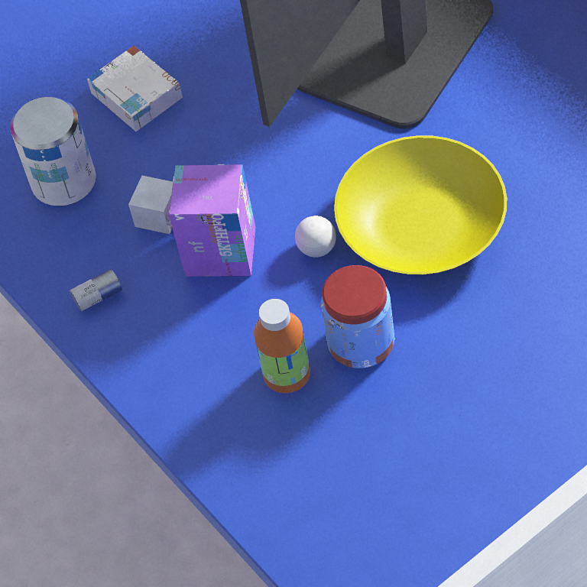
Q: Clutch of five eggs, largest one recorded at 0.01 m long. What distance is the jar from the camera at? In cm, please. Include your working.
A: True span ≈ 7.0 cm
Opposite edges: (323, 320), (392, 312)
Span in the image = √((392 - 323)² + (320 - 312)²) = 69 px
Focal length ≈ 1920 px
Depth = focal length × true span / span in the image = 1920 × 7.0 / 69 = 194.8 cm
